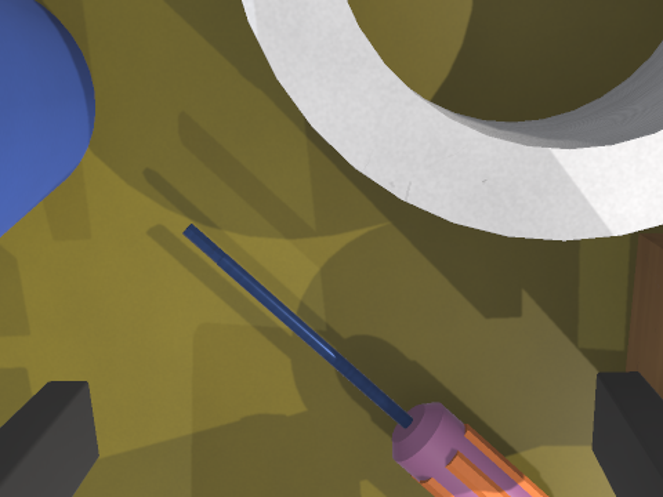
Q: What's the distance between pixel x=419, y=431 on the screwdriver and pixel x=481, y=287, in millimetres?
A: They're about 36 mm apart.
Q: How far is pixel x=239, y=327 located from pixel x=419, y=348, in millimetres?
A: They're about 43 mm apart.
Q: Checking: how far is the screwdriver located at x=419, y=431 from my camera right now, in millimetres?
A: I'd say 164 mm.
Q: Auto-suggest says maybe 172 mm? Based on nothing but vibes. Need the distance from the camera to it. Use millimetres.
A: The camera is 164 mm from the screwdriver located at x=419, y=431.
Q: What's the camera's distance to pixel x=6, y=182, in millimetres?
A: About 112 mm.
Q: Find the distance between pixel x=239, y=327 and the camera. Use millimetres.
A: I'd say 176 mm.
